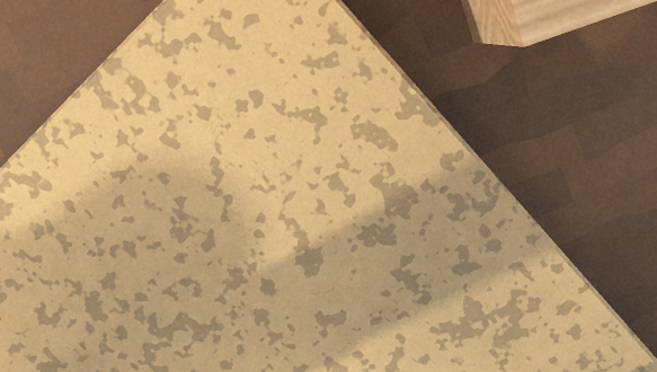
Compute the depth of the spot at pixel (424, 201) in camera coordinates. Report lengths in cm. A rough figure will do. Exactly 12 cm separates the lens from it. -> 12
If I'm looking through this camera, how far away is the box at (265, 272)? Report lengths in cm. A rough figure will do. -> 12
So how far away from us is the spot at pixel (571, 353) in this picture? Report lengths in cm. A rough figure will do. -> 12
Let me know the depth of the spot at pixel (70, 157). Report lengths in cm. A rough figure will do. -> 12
